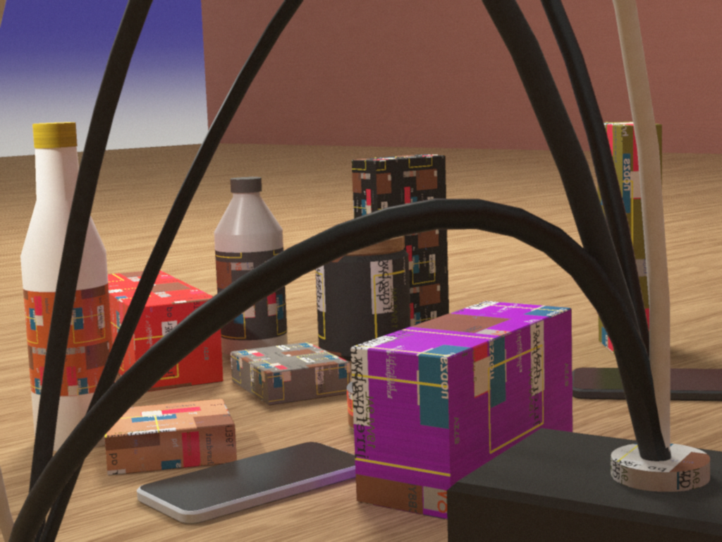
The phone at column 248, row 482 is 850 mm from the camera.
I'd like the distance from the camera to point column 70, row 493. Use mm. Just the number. 497
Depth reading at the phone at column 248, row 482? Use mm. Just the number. 850
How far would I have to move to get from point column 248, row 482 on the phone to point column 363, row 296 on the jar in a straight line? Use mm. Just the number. 416
